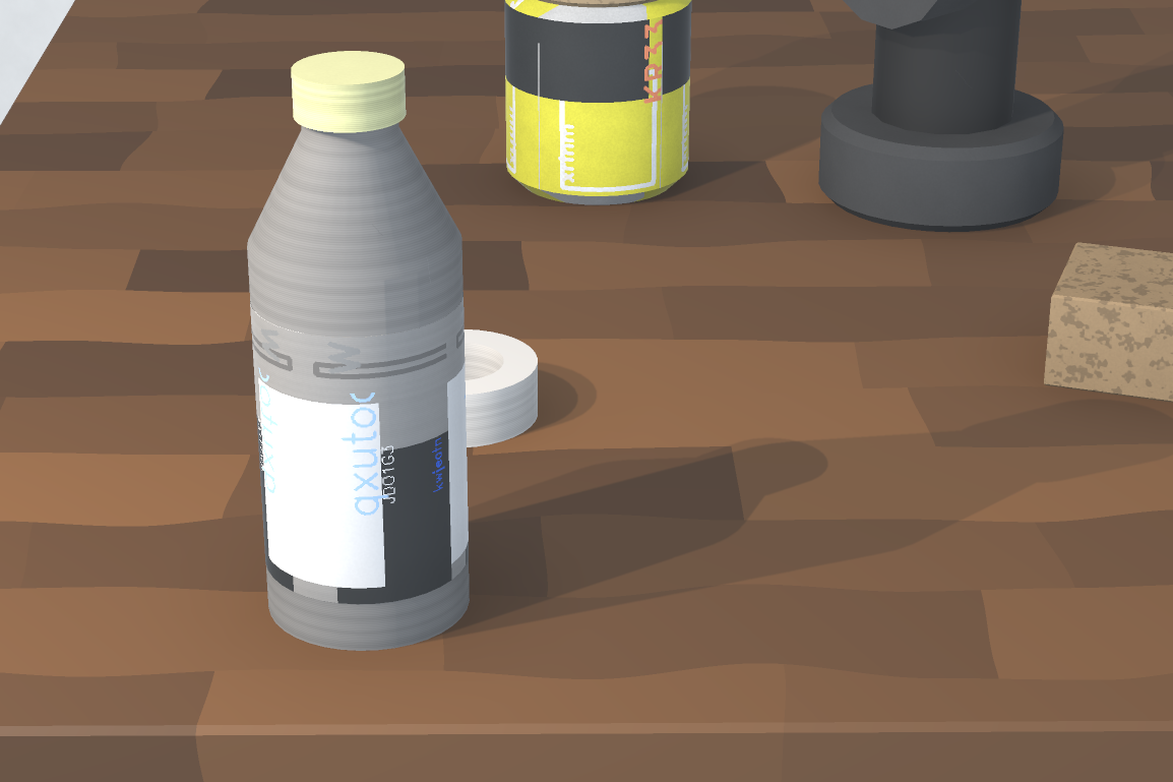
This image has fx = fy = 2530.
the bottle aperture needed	6 cm
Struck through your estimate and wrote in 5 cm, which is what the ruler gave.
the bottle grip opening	5 cm
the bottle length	14 cm
